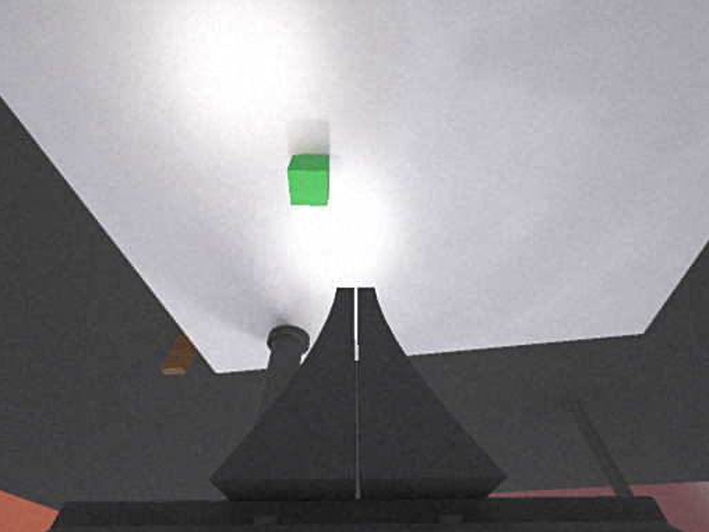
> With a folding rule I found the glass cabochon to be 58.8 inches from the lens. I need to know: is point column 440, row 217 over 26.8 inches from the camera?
no
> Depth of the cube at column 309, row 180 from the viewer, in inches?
~15.4 inches
